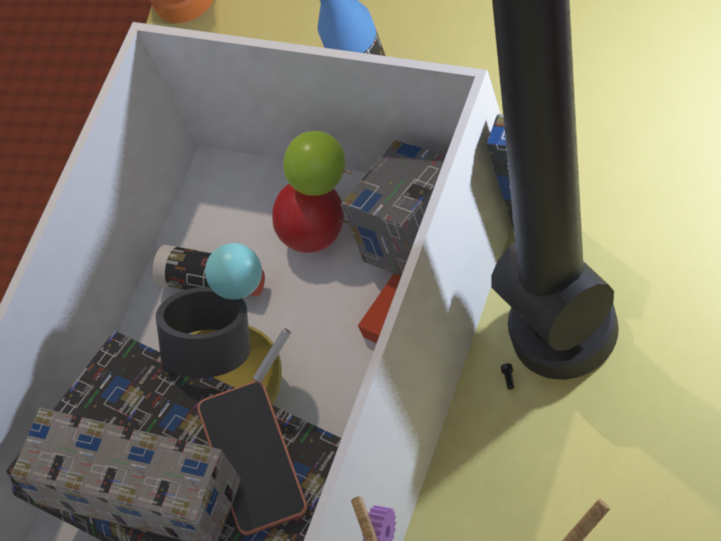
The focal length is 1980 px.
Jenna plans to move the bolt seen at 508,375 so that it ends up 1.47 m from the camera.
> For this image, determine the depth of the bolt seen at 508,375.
about 2.02 m
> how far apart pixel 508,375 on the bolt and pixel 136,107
about 0.49 m
